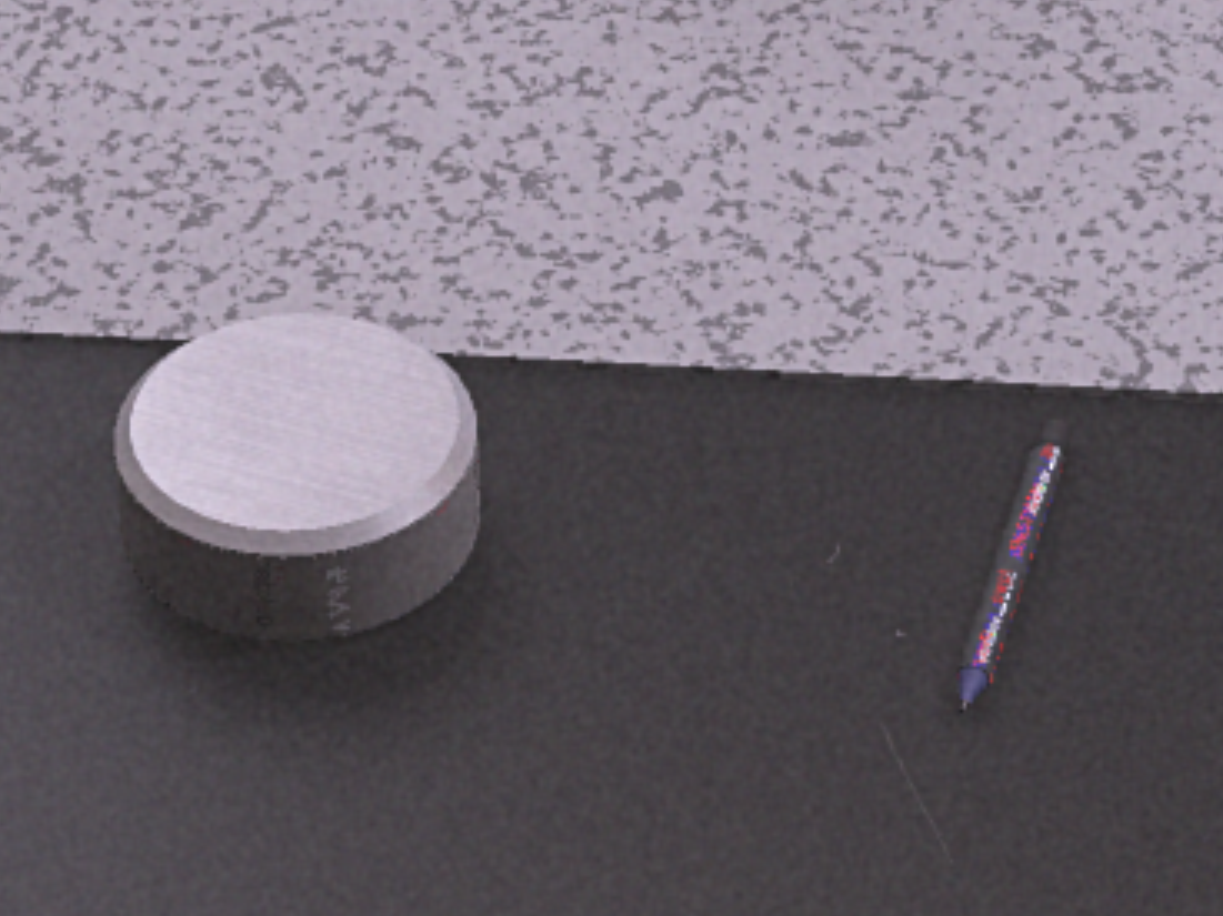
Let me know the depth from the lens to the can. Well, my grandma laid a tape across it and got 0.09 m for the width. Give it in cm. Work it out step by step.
Physical size = 9.0 cm (from the question)
Edges: (116, 488), (475, 466)
Size in the image = √((475 - 116)² + (488 - 466)²) = 360 px
Focal length ≈ 6340 px
Depth = focal length × physical size / size in the image = 6340 × 9.0 / 360 = 158.5 cm
